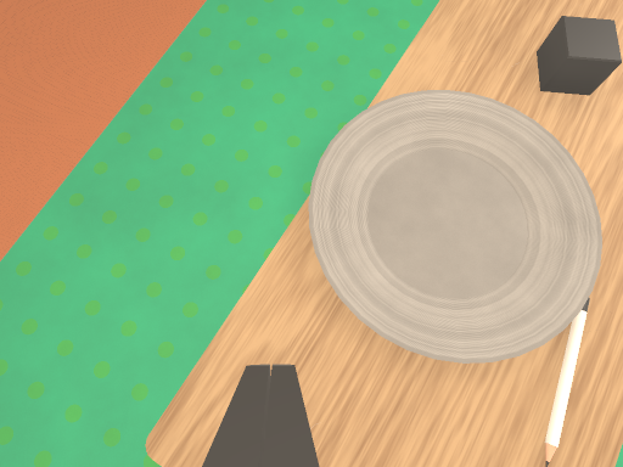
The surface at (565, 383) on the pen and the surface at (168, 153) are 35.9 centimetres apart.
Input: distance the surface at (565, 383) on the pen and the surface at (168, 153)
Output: 35.9 centimetres
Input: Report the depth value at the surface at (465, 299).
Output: around 32.8 centimetres
